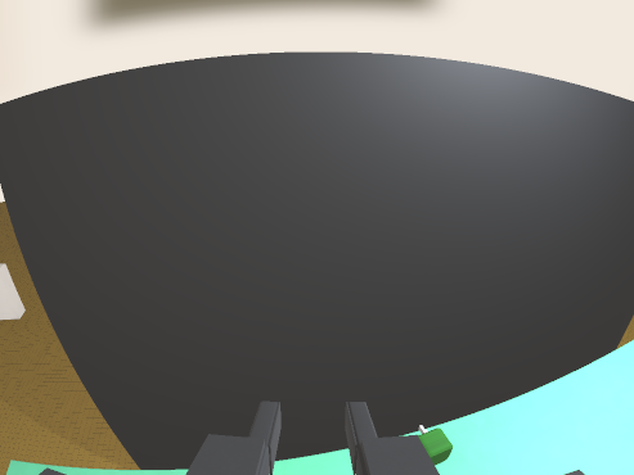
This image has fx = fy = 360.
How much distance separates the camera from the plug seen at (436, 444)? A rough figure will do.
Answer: Maybe 0.39 meters.
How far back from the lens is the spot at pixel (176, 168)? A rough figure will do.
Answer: 0.54 meters from the camera.
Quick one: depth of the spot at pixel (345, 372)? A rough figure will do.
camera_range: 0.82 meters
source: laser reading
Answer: The camera is 0.82 meters from the spot at pixel (345, 372).
